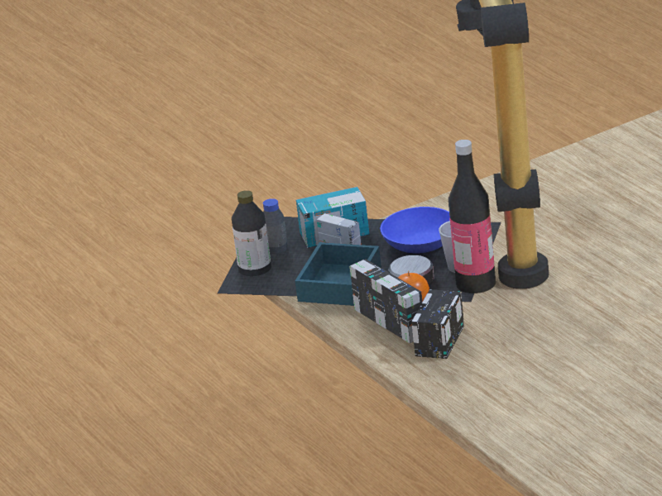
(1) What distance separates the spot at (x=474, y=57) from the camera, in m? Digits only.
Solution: 7.43
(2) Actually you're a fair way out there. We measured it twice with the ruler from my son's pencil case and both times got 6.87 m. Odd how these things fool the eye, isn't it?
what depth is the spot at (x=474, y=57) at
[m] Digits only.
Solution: 6.87
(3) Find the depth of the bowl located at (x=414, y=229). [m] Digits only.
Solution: 4.95
